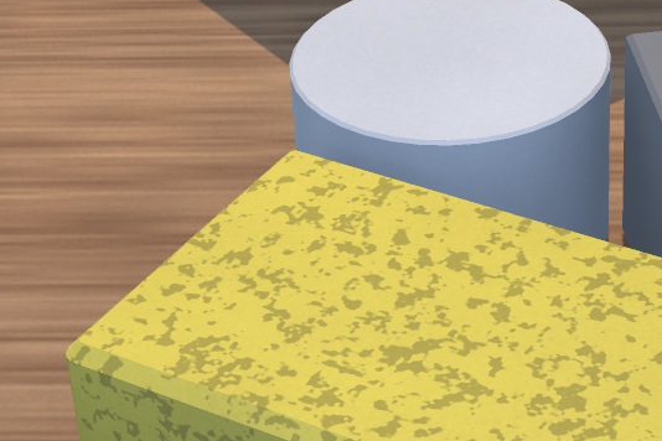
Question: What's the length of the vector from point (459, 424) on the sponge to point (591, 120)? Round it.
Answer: 3 inches

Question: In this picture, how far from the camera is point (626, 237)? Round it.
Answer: 14 inches

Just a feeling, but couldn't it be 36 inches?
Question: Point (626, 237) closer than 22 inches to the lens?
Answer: Yes

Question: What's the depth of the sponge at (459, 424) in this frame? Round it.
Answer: 11 inches

